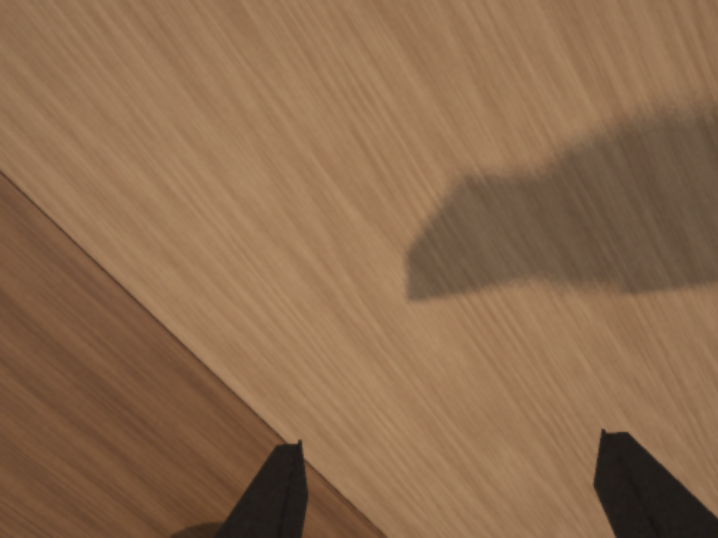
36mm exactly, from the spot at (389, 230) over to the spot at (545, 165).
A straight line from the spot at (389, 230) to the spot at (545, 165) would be 36mm long.
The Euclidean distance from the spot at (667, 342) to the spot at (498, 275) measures 47mm.
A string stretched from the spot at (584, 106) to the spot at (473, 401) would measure 75mm.
